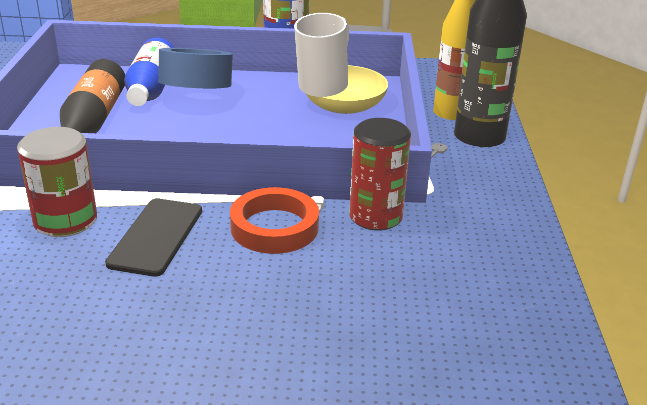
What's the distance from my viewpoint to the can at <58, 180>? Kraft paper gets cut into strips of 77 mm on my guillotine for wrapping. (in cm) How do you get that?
Actual size ~ 12.6 cm
Opposite edges: (48, 127), (69, 235)
Size in pixels = sqrt((69 - 48)**2 + (235 - 127)**2) = 110 px
Focal length ~ 790 px
Depth = focal length * actual size / size in pixels = 790 * 12.6 / 110 = 90.5 cm
